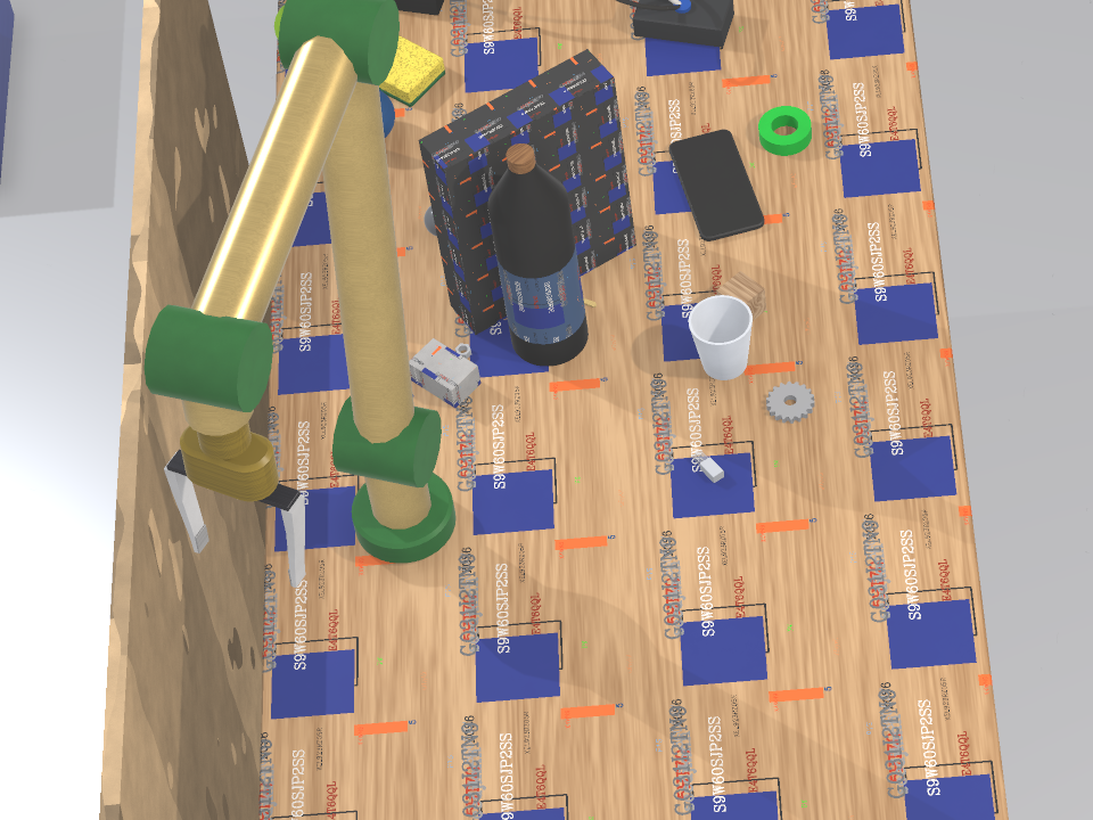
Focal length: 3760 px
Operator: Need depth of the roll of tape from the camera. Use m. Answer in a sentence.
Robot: The camera is 4.43 meters from the roll of tape.
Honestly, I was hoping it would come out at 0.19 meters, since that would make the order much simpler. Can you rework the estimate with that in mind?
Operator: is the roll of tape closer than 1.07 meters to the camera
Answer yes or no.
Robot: no
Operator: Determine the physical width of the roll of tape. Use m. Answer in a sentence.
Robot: My estimate is 0.06 meters.
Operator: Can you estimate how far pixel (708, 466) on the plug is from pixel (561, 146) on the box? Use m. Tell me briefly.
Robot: approx 0.39 meters
